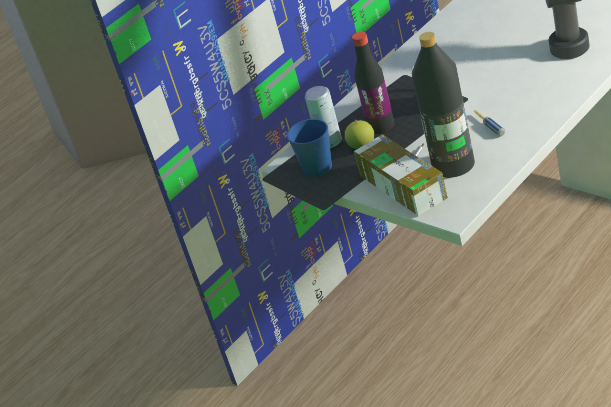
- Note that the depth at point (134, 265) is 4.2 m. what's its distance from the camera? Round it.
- 4.2 m
